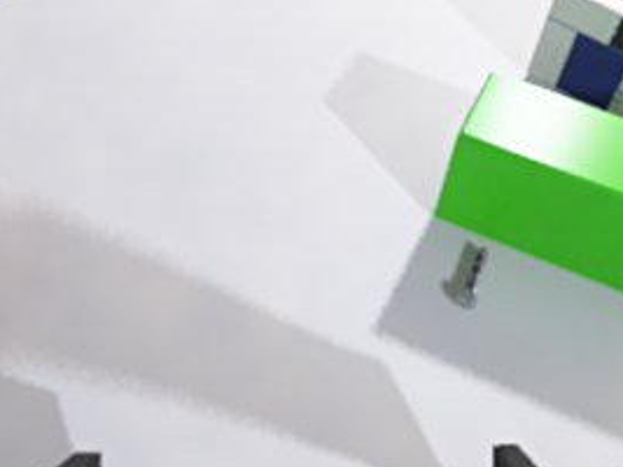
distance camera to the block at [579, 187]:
17 cm
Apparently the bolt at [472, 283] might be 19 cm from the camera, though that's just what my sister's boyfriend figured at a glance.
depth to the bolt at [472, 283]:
18 cm
